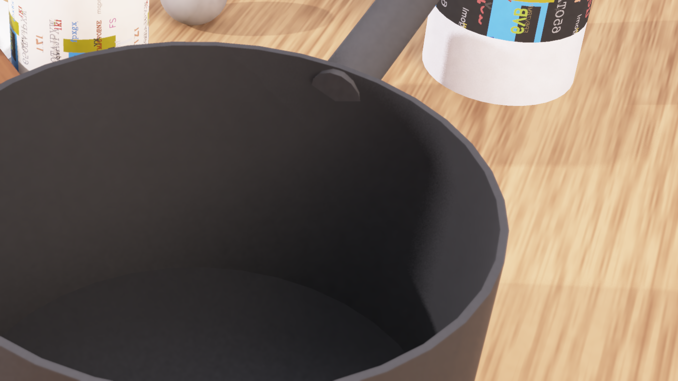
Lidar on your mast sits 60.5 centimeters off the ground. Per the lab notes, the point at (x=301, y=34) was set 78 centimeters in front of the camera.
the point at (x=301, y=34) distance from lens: 78 centimeters
